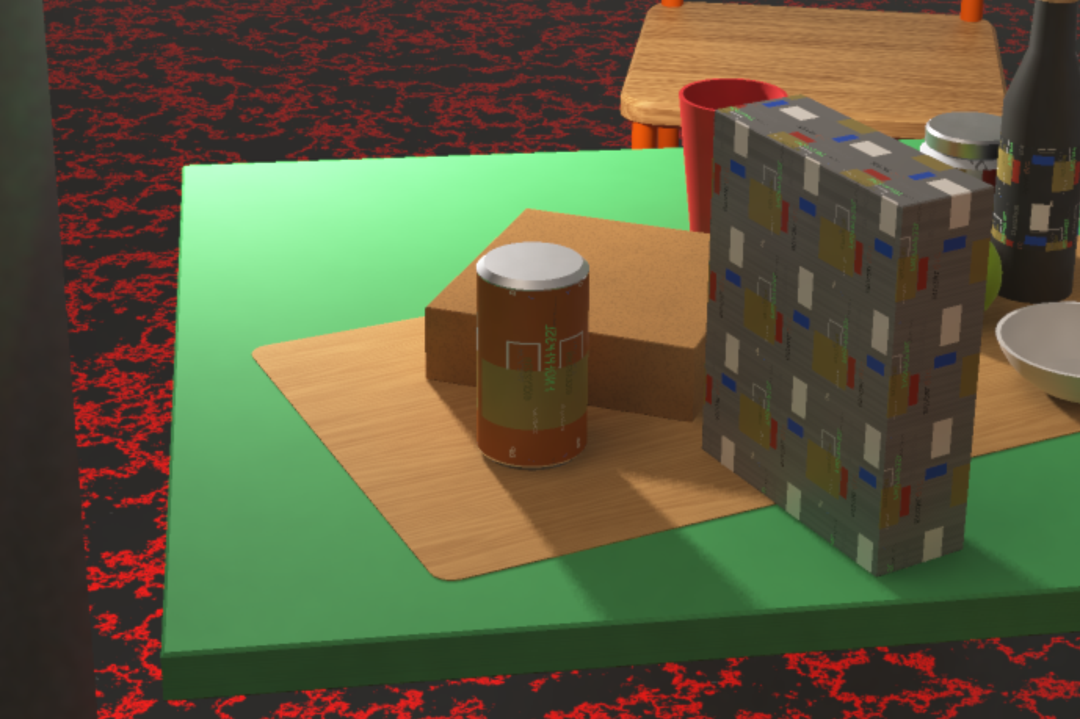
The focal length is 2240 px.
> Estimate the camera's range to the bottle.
~1.53 m
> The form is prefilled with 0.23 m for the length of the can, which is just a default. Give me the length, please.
~0.13 m
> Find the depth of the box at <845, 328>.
~1.2 m
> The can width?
~0.06 m
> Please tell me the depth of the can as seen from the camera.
~1.29 m
